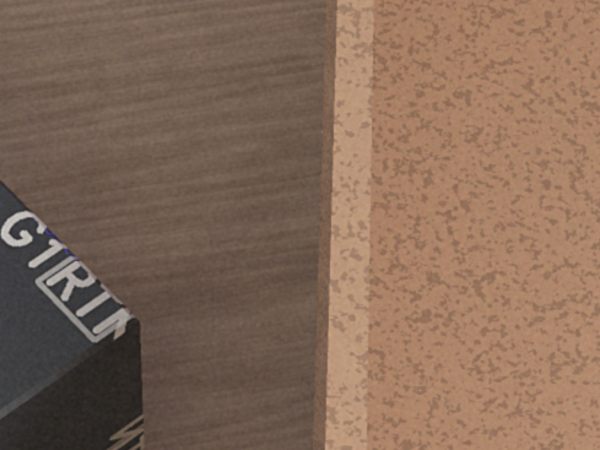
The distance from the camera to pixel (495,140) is 43.2 cm.
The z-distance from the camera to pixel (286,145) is 43.4 cm.
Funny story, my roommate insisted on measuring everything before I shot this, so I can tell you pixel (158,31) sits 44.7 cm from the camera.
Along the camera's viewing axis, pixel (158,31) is 44.7 cm out.
